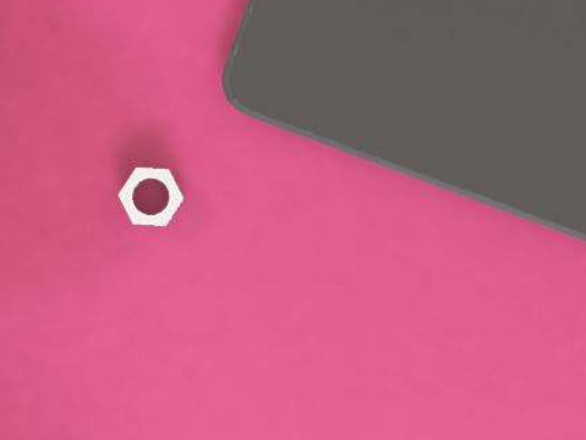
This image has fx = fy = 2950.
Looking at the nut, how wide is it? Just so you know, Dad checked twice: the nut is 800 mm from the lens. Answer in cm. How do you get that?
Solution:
Depth = 80.0 cm (from the question)
Edges: (126, 209), (176, 184)
Apparent size = sqrt((176 - 126)^2 + (209 - 184)^2) = 56 px
True size = depth * apparent size / focal length = 80.0 * 56 / 2950 = 1.5 cm
